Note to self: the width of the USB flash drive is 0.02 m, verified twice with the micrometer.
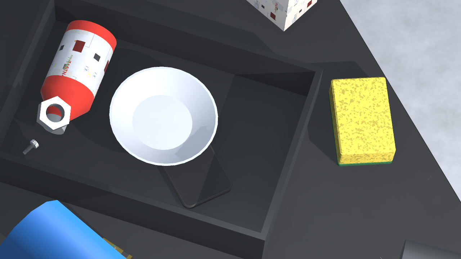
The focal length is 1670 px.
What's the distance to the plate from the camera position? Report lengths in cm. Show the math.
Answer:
Physical size: about 14.1 cm
Endpoints: (111, 103), (216, 129)
Apparent size = sqrt((216 - 111)^2 + (129 - 103)^2) = 108 px
Distance = focal length * physical size / apparent size = 1670 * 14.1 / 108 = 218.0 cm
